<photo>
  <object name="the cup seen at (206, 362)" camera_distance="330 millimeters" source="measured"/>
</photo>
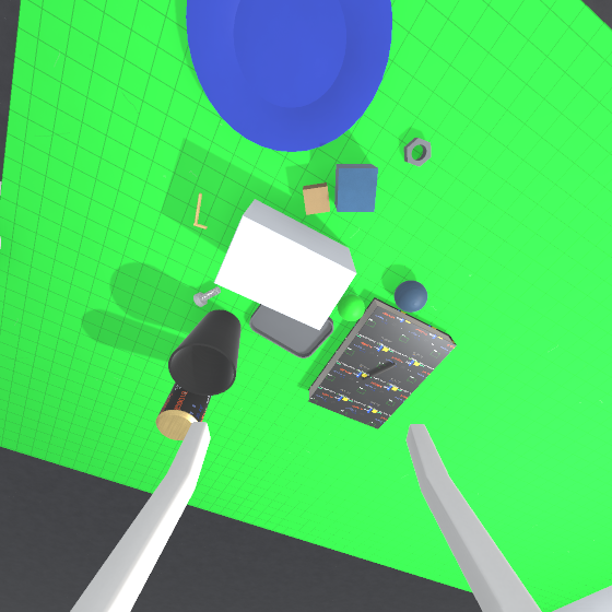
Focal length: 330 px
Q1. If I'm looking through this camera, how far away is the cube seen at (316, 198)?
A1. It's 266 millimeters away.

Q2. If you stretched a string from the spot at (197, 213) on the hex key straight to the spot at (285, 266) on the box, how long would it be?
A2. 104 millimeters

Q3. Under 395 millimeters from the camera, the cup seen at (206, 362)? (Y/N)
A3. Y.

